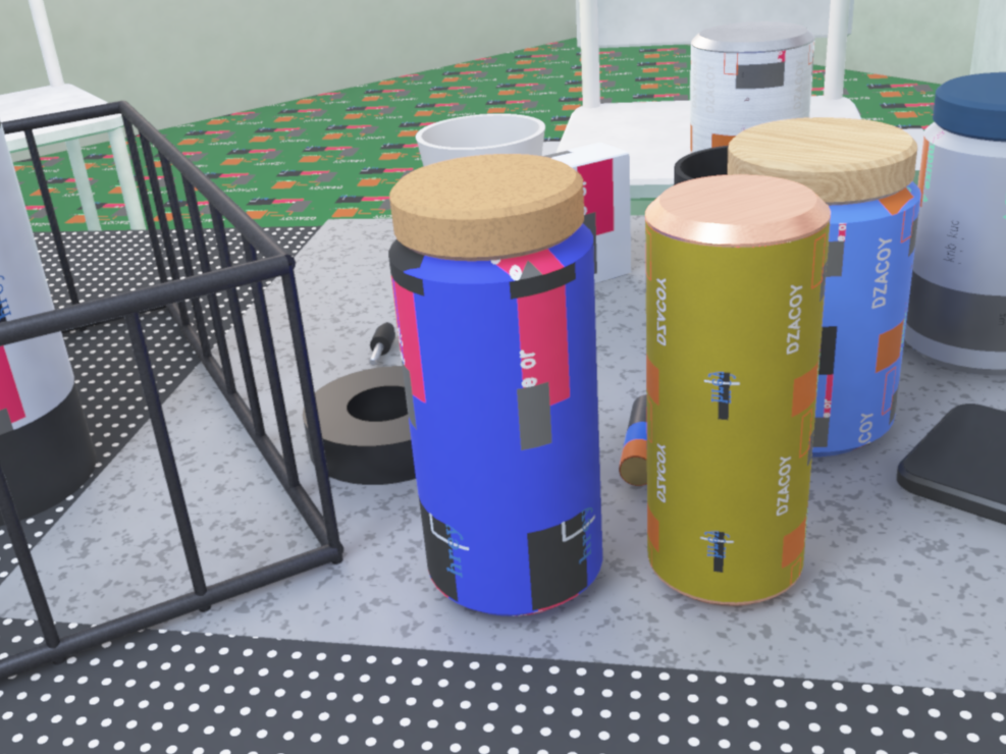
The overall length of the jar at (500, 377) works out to 148 millimeters.
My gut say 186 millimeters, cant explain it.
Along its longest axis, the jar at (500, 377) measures 148 millimeters.
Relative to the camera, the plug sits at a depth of 542 millimeters.
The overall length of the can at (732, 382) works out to 138 millimeters.
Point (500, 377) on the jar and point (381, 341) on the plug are 237 millimeters apart.
